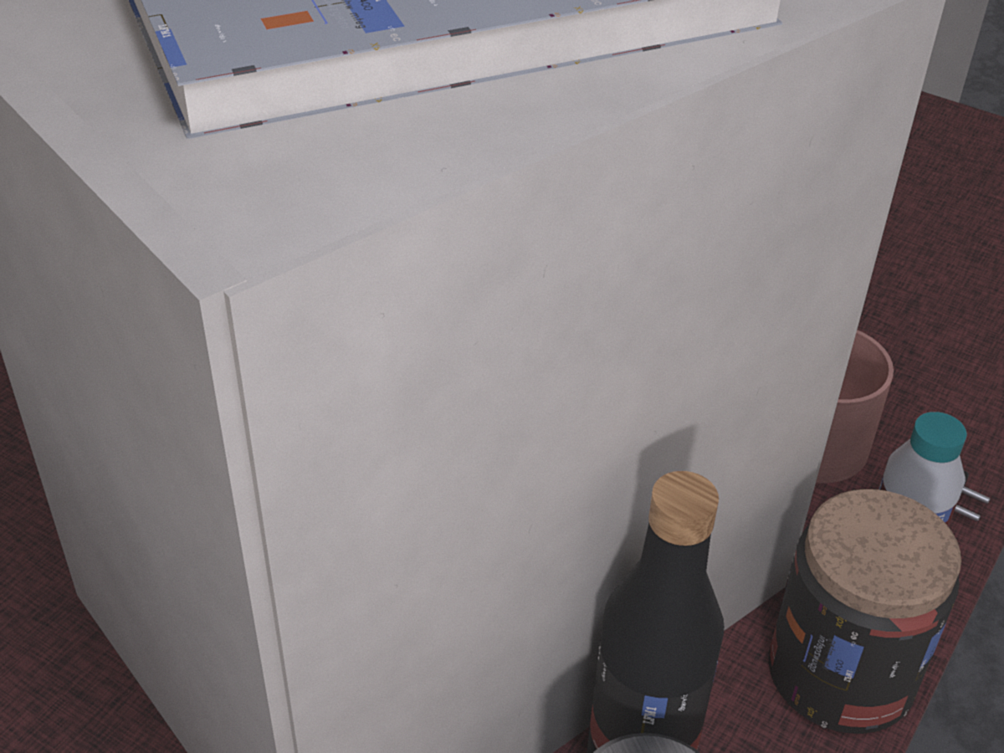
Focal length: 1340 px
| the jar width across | 8.5 cm |
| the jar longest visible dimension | 14.2 cm |
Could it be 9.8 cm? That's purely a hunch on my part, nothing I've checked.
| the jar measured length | 14.2 cm |
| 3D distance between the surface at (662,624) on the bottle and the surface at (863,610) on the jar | 13.5 cm |
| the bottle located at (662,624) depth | 63.6 cm |
